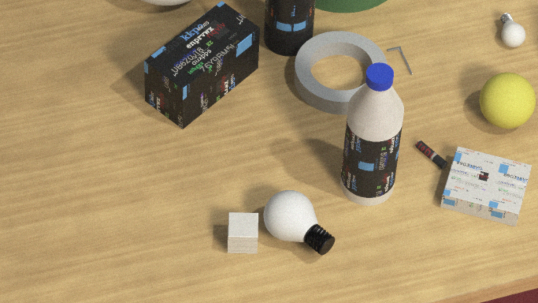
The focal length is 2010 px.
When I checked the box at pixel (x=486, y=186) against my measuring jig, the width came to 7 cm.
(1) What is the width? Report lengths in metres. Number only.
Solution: 0.07
